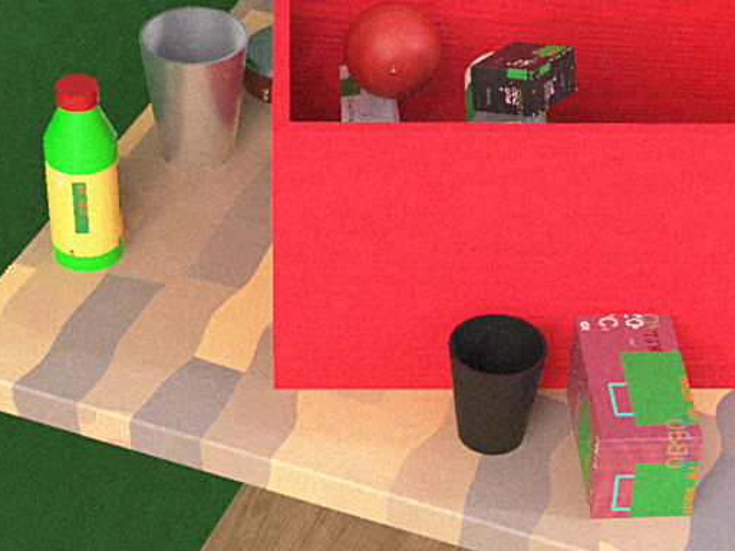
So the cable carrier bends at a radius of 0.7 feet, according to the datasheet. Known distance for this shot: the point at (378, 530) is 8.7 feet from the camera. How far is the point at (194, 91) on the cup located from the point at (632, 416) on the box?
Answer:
1.5 feet.
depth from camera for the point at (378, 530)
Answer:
8.7 feet.
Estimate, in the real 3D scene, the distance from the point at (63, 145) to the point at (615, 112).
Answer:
1.5 feet.
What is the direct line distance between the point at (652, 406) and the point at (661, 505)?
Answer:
0.2 feet.
